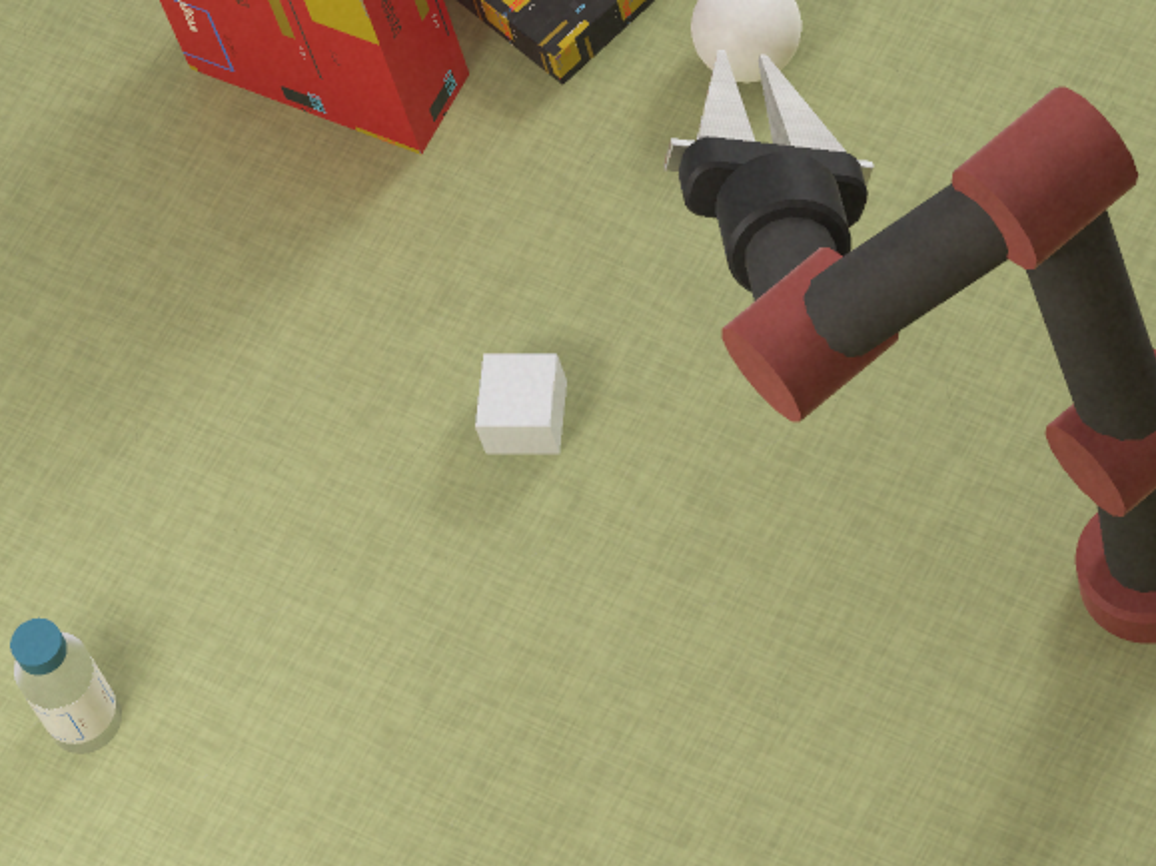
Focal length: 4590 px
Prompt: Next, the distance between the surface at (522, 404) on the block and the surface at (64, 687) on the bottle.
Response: 0.32 m.

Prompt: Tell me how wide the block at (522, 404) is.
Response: 0.05 m.

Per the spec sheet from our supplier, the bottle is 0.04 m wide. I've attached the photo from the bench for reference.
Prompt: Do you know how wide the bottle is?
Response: 0.04 m.

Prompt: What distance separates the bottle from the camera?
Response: 2.43 m.

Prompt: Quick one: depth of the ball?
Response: 2.56 m.

